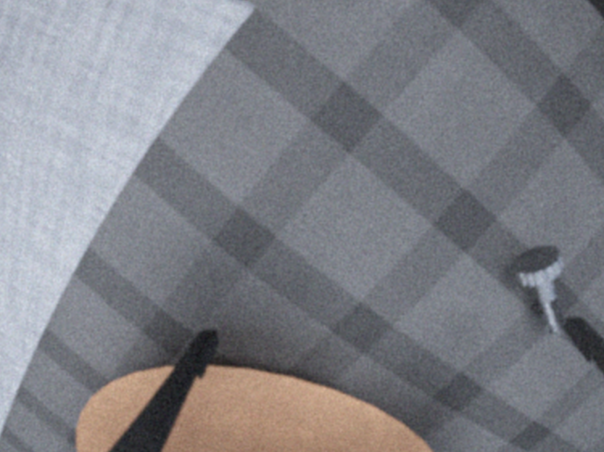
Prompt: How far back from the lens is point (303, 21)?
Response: 5.2 inches from the camera.

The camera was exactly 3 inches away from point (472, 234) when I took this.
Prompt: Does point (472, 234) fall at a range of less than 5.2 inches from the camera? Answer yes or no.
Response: yes

